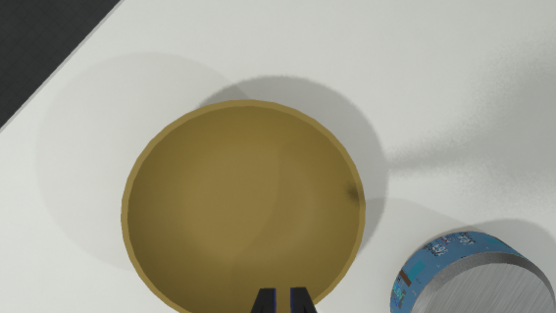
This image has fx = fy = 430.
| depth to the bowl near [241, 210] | 23 centimetres. |
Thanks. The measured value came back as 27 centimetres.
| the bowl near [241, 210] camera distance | 27 centimetres. |
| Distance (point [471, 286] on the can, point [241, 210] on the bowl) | 15 centimetres. |
